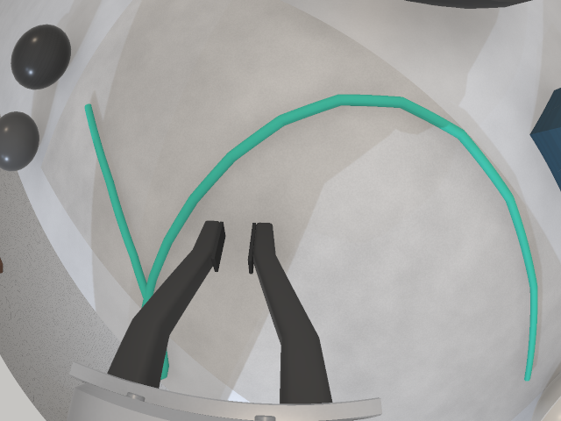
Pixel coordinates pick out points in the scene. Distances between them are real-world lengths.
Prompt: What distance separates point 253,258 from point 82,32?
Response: Approx. 9.6 in.

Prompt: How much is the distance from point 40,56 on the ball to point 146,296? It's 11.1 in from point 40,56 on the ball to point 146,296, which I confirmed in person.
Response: 11.1 in.

